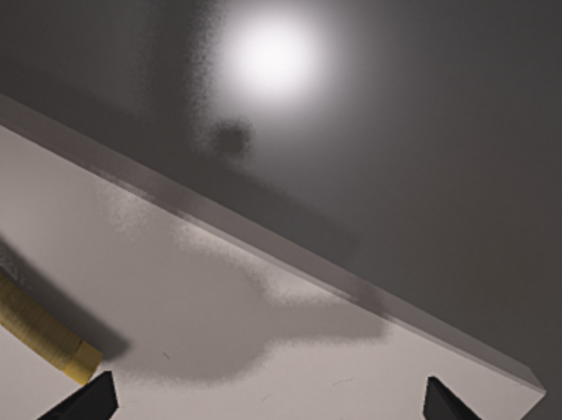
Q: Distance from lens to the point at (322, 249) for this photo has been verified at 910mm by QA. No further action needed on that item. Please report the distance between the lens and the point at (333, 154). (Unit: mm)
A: The camera sees the point at (333, 154) at a depth of 837mm.
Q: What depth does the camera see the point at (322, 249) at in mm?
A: The camera sees the point at (322, 249) at a depth of 910mm.
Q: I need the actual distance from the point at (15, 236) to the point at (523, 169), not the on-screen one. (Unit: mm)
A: Taking depth into account, the point at (15, 236) and the point at (523, 169) are 1031mm apart.
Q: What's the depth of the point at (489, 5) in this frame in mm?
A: Seen from the camera, the point at (489, 5) lies at a depth of 729mm.
